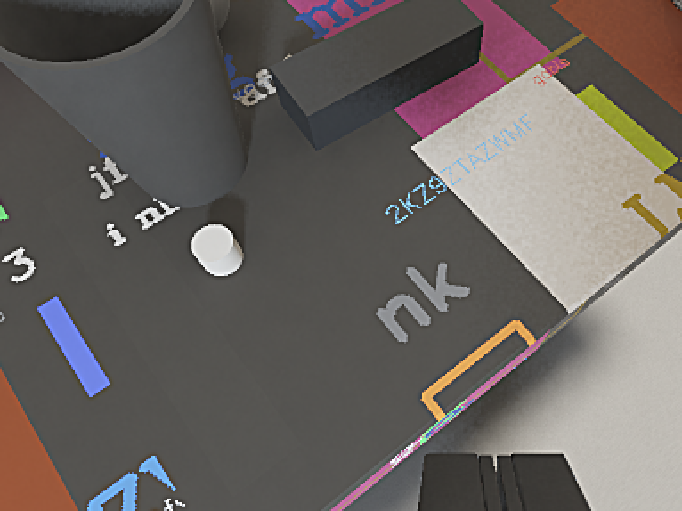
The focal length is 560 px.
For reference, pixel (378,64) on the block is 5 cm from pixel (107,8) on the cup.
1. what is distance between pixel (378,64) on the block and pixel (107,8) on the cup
5 cm
